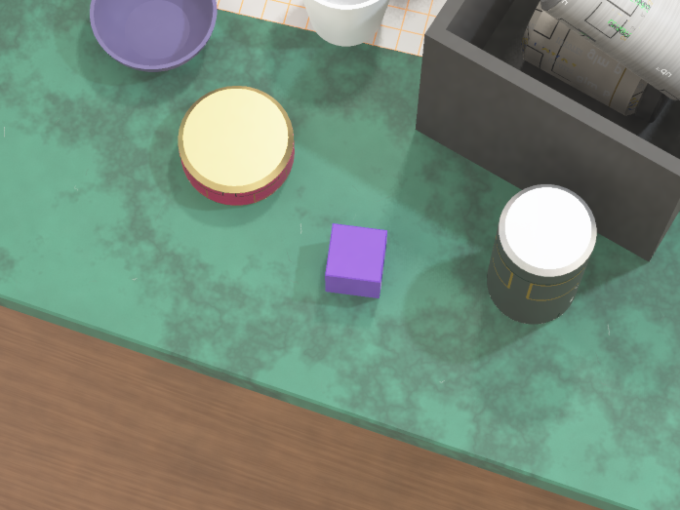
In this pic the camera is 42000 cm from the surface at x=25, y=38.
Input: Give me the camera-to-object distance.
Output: About 148 cm, going by the photo. Is 42000 cm a typo?
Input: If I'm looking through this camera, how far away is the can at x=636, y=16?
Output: ~131 cm
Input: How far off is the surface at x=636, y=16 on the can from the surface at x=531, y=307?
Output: ~22 cm
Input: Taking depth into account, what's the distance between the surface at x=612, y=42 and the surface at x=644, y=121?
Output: ~15 cm
